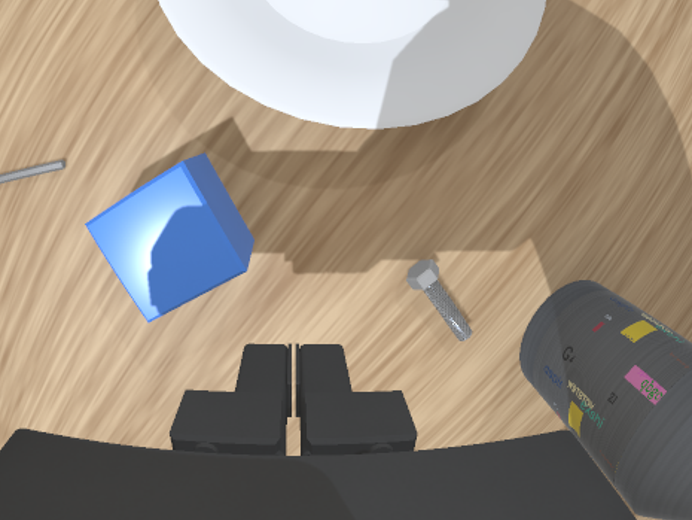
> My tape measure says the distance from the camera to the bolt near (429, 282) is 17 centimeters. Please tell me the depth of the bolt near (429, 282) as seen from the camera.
17 centimeters.
